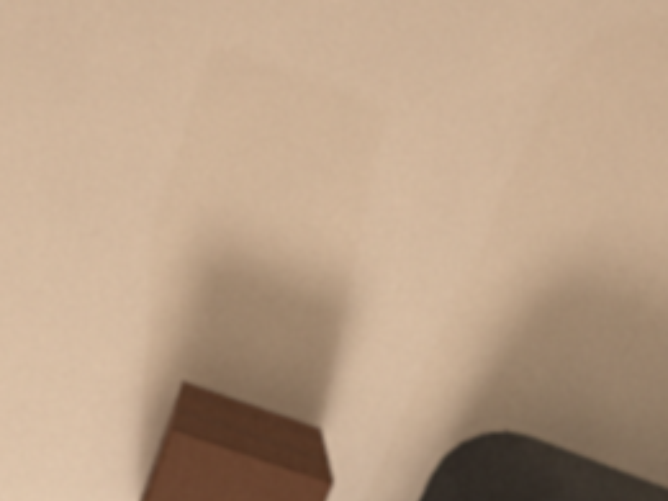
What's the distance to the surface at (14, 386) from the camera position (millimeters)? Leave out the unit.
321
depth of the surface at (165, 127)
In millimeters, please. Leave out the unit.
314
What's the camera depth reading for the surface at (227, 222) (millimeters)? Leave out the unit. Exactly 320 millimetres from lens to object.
320
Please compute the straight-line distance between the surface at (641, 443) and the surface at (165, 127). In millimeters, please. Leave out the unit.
197
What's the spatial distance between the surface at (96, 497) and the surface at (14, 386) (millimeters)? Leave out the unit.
49
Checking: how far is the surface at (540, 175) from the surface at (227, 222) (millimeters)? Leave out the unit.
104
